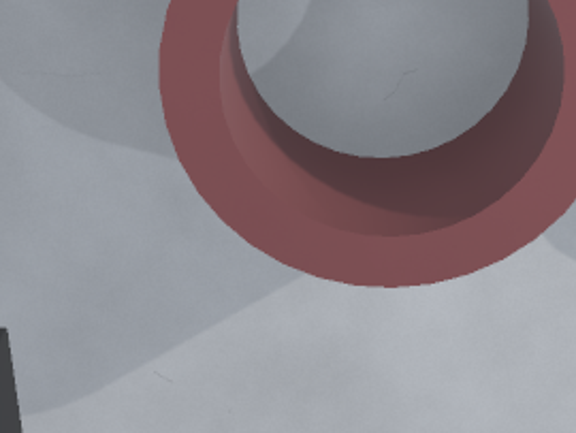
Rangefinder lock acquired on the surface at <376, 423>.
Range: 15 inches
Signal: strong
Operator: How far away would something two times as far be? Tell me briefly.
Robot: That would be 30 inches.
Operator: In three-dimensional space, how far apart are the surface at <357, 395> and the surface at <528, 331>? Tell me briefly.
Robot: Straight line: 2.4 inches.
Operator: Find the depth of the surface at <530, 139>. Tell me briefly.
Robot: The camera is 11.4 inches from the surface at <530, 139>.
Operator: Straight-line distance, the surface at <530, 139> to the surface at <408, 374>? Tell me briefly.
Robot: I get 4.4 inches.
